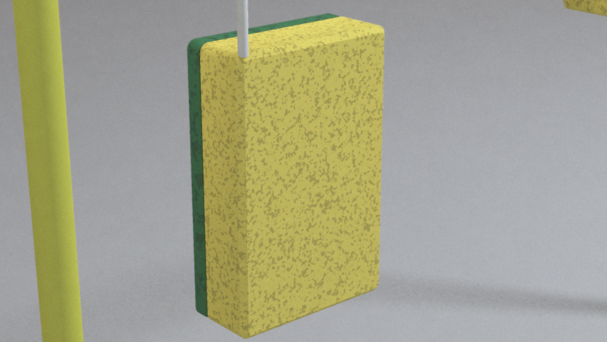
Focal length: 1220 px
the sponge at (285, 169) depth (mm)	396
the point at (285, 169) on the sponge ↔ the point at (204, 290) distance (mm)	54
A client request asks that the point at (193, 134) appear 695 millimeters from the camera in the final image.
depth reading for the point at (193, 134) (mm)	399
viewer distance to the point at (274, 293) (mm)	407
